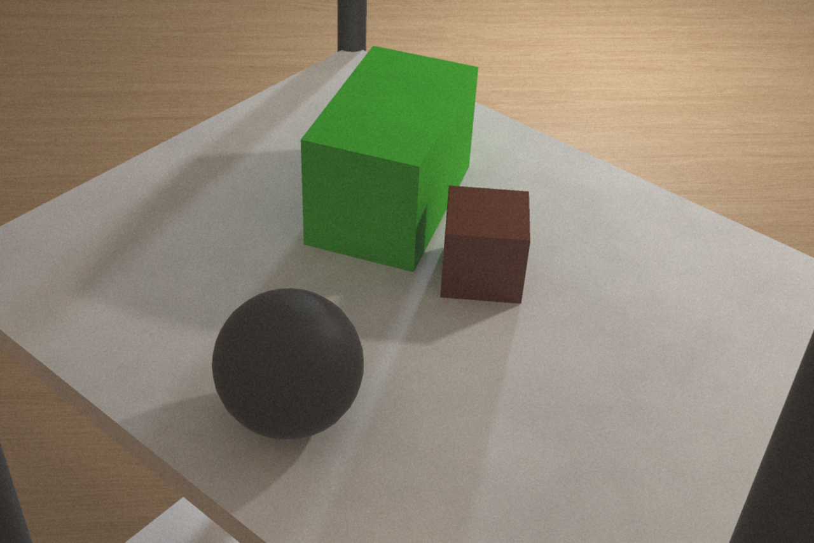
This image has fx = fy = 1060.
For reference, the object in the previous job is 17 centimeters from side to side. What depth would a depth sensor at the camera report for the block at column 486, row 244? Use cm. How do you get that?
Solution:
Actual size ≈ 3.6 cm
Endpoints: (444, 241), (529, 247)
Size in the image = √((529 - 444)² + (247 - 241)²) = 85 px
Distance = focal length × actual size / size in the image = 1060 × 3.6 / 85 = 44.9 cm
